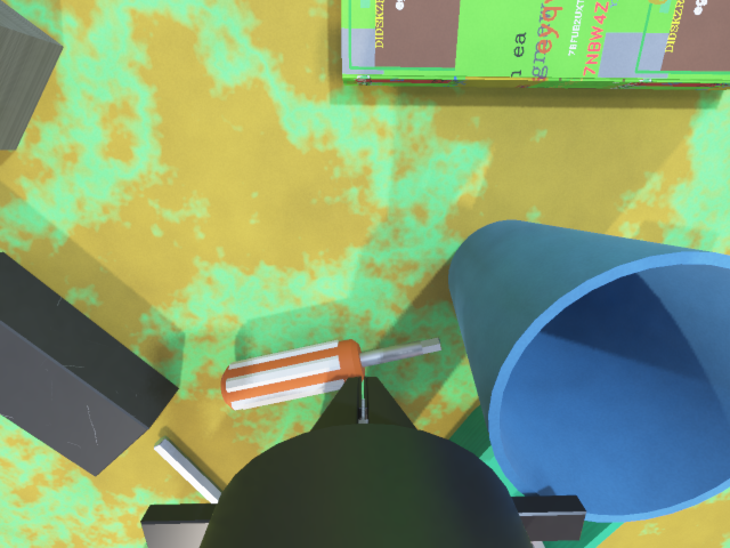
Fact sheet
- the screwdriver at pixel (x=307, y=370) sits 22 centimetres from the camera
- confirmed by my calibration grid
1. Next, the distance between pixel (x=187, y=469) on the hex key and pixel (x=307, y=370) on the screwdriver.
13.5 centimetres
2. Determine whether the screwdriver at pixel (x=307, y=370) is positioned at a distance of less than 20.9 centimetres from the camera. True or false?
False
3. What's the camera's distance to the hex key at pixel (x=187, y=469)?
26.9 centimetres
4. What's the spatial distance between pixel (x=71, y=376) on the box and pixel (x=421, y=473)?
21.2 centimetres
